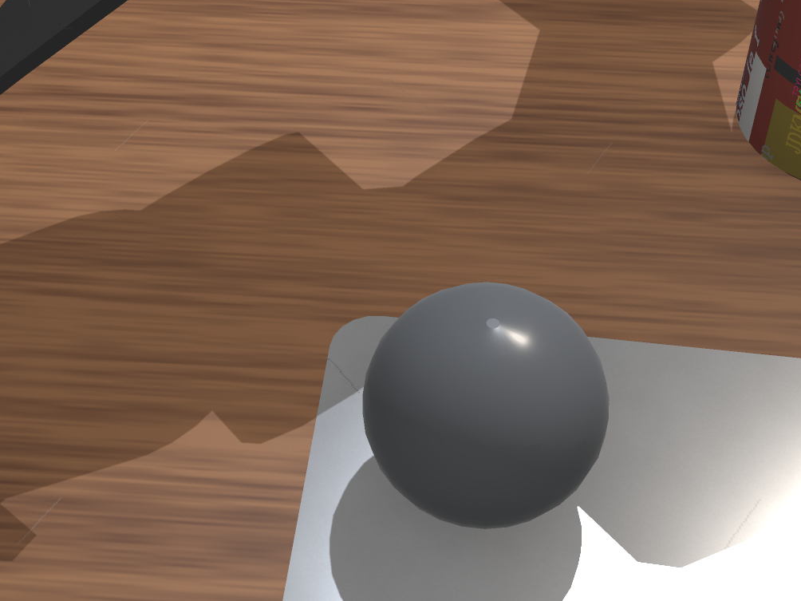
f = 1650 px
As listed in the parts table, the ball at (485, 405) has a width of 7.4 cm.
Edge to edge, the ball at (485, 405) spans 7.4 cm.
